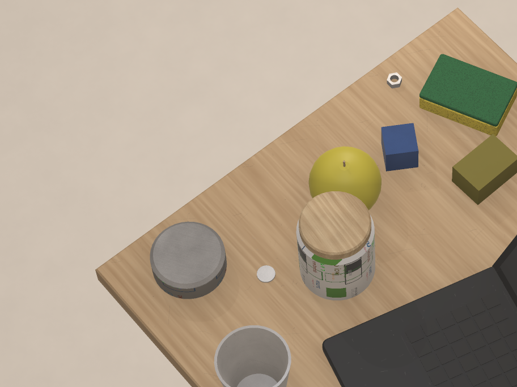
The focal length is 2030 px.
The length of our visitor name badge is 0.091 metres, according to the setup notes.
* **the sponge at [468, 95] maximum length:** 0.1 metres.
